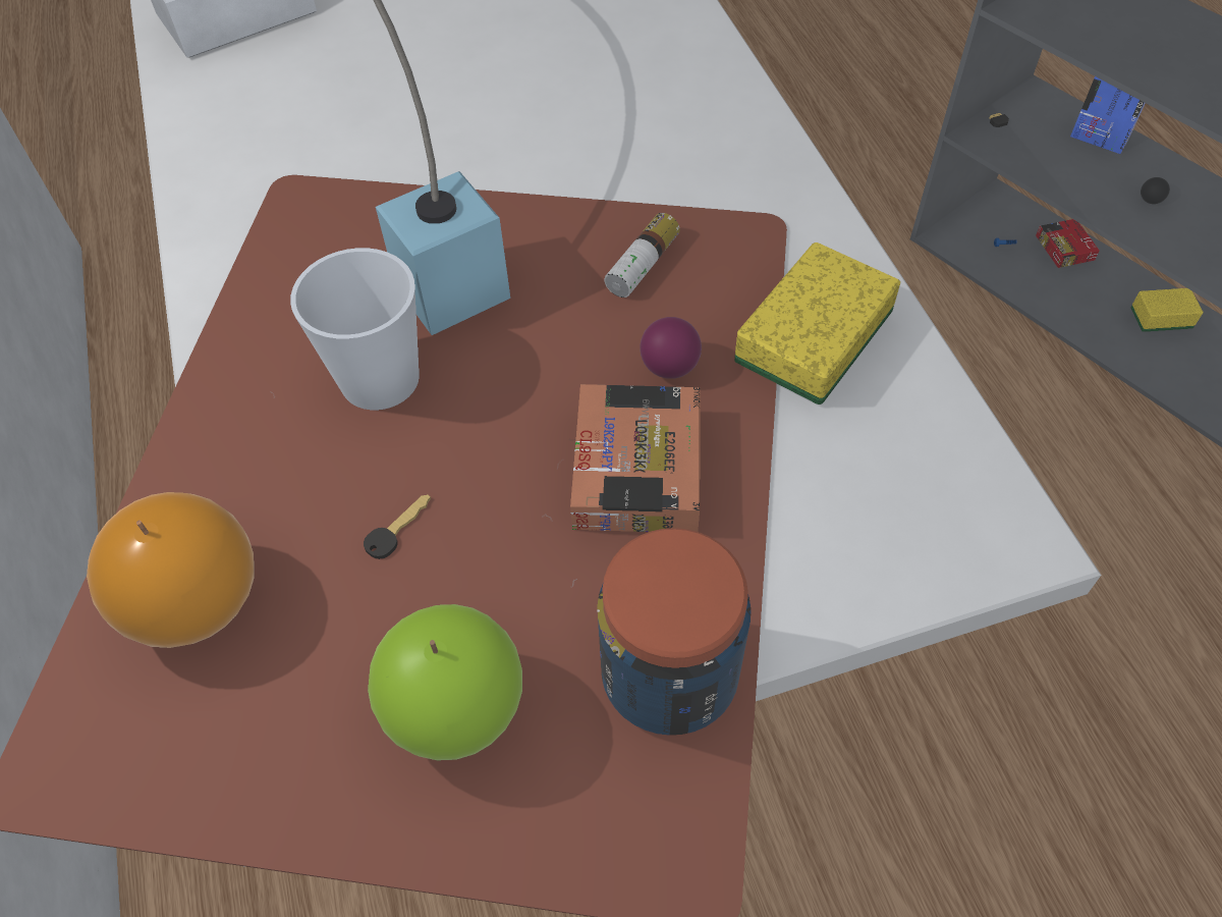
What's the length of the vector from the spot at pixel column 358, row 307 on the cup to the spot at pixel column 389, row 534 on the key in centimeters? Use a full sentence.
The direct distance between the spot at pixel column 358, row 307 on the cup and the spot at pixel column 389, row 534 on the key works out to 15.6 centimetres.
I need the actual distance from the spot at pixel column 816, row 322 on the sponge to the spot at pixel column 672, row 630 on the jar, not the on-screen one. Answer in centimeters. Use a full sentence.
Going straight from the spot at pixel column 816, row 322 on the sponge to the spot at pixel column 672, row 630 on the jar covers 27.7 centimetres.
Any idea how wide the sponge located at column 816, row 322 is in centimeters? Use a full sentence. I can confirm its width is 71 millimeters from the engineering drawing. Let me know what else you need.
The width of the sponge located at column 816, row 322 is 7.1 centimetres.
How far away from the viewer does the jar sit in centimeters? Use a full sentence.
The range from the camera to the jar is 49.4 centimetres.
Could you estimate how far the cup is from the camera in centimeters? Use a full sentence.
The distance from the camera to the cup is 69.1 centimetres.
